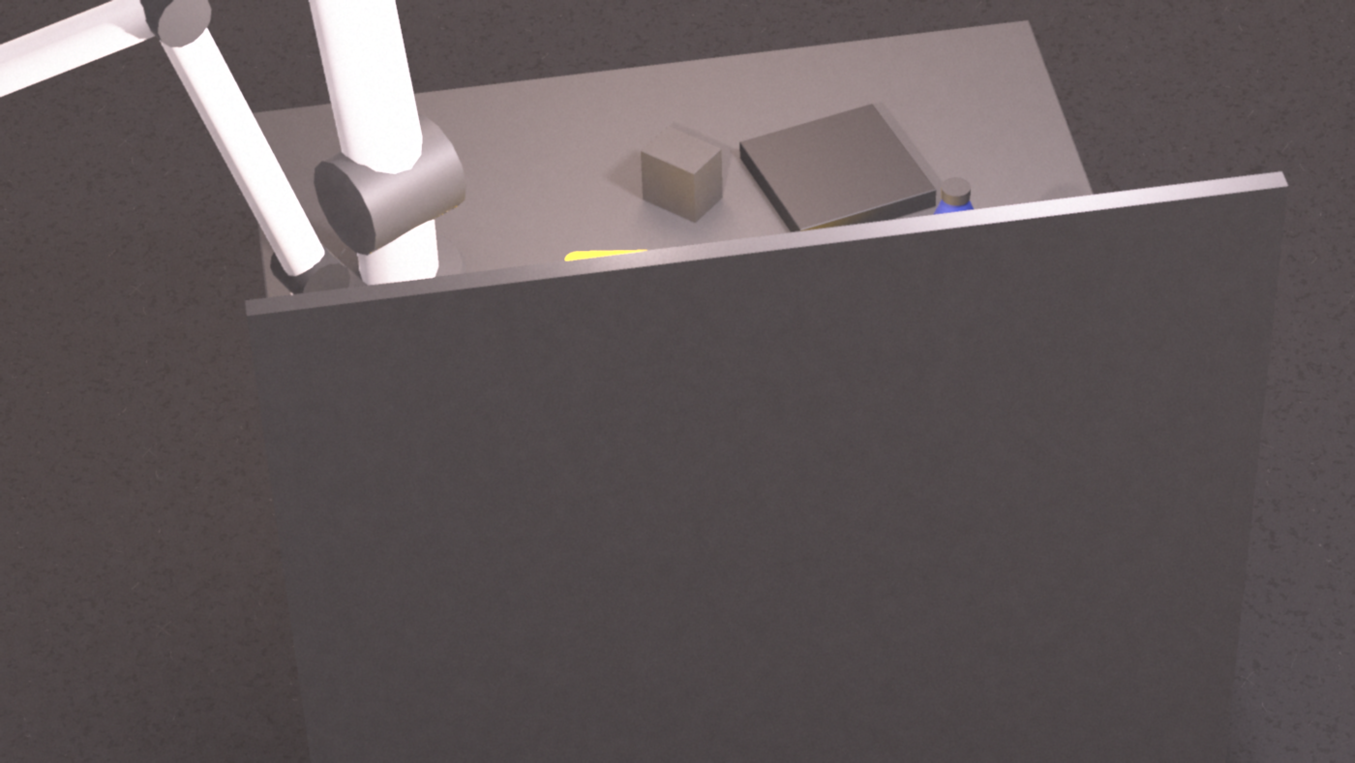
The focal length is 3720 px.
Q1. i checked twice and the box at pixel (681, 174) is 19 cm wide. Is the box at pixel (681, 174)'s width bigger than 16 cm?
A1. yes

